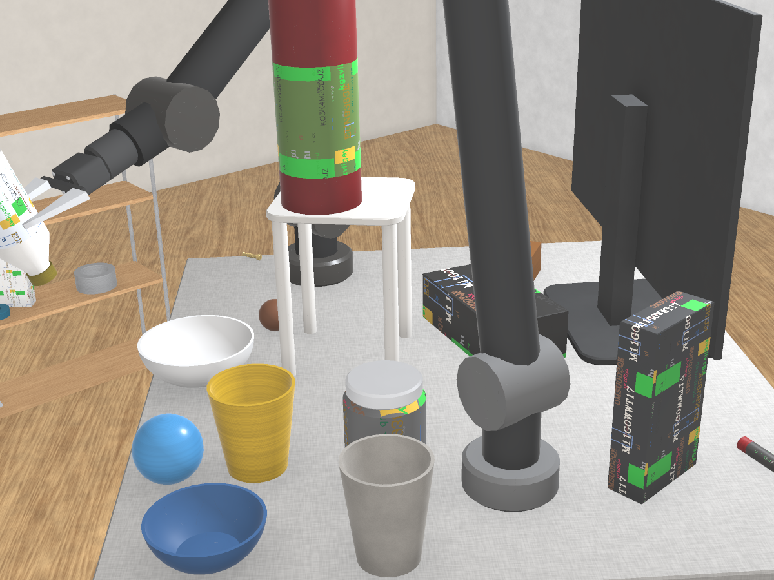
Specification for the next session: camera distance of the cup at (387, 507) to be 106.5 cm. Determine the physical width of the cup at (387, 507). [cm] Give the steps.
Distance ≈ 84.8 cm
Endpoints: (347, 512), (429, 497)
Size in the image = √((429 − 347)² + (512 − 497)²) = 83 px
Focal length ≈ 1050 px
Physical size = distance × size in the image ÷ focal length = 84.8 × 83 ÷ 1050 = 6.7 cm
